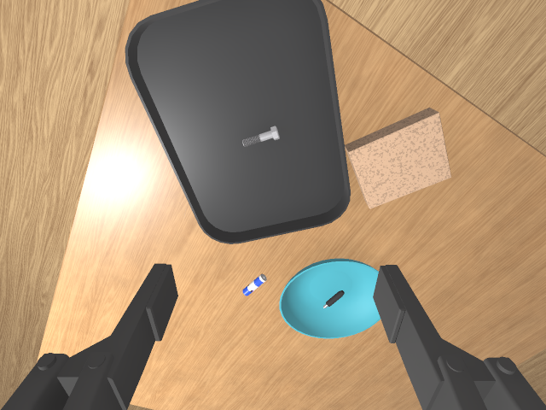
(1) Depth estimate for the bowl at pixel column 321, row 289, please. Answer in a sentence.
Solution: The camera is 539 millimetres from the bowl at pixel column 321, row 289.
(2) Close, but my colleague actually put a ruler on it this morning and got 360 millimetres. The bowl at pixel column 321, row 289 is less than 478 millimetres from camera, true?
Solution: Yes.
